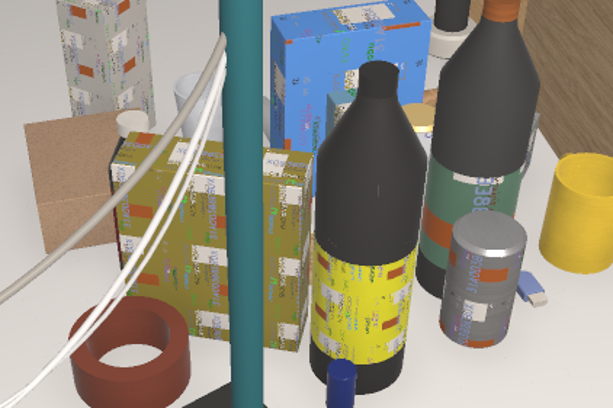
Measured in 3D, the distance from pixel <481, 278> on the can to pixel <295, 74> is 0.296 meters.
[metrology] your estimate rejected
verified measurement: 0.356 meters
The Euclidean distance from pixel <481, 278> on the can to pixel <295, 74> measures 0.356 meters.
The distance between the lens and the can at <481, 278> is 1.095 meters.
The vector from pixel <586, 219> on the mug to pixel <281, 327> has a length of 0.393 meters.
